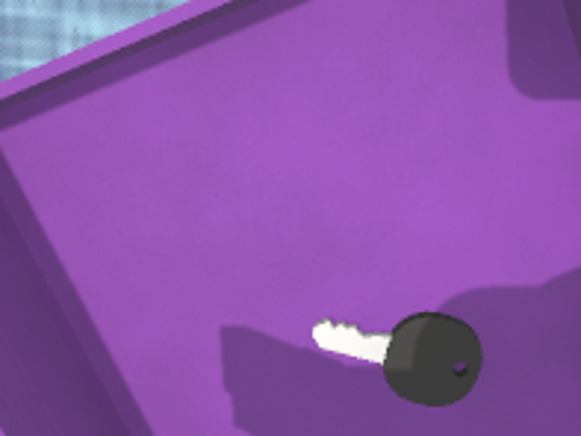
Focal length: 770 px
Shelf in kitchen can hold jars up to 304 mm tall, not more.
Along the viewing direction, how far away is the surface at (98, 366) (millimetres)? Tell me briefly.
Looks like 203 mm.
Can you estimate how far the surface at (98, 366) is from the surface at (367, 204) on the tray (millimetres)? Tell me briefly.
82 mm or so.
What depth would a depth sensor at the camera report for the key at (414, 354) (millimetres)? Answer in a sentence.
The depth is 190 mm.
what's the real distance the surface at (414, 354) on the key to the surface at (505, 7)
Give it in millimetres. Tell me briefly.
Roughly 85 mm.
